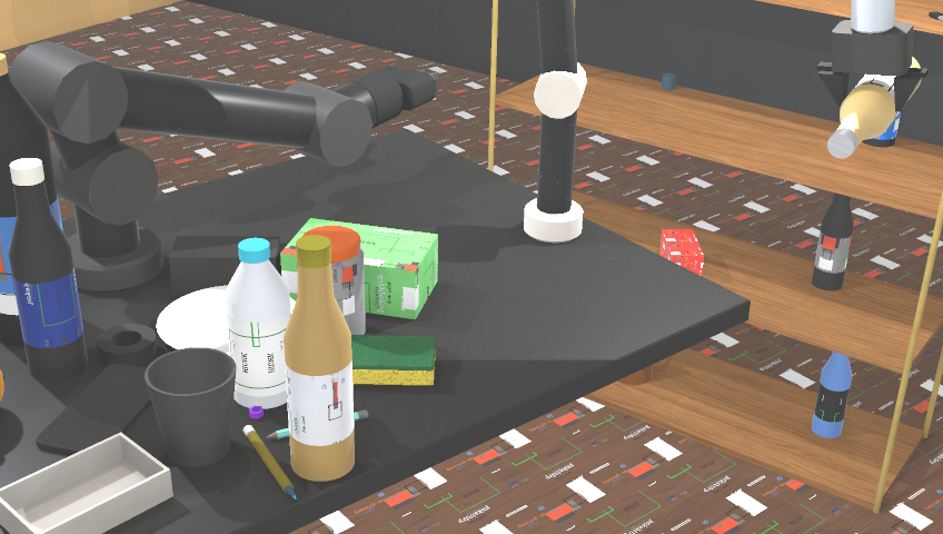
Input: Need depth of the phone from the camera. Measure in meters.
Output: 1.203
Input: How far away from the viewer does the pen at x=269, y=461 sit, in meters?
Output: 1.135
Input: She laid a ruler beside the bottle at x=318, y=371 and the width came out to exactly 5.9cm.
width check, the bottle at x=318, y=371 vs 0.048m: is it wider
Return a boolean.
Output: True
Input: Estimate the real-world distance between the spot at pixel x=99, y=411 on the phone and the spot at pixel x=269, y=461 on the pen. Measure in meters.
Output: 0.197
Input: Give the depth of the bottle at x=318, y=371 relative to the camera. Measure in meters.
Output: 1.076
